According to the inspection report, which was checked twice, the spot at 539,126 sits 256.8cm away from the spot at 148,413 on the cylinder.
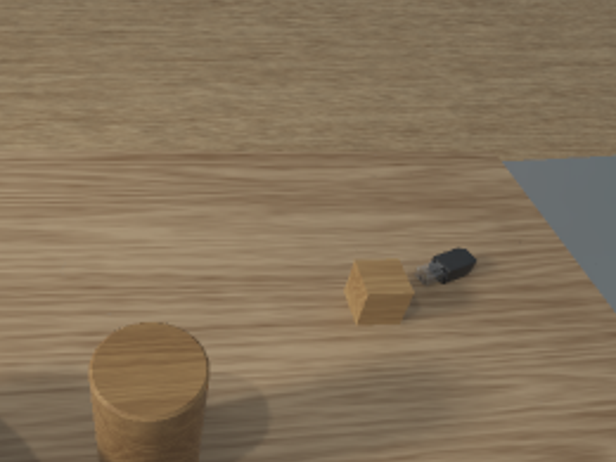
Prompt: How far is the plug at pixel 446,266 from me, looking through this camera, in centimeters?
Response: 52.3 cm from the camera.

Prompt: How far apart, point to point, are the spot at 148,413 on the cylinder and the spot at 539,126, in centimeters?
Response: From what you told me, 256.8 cm.

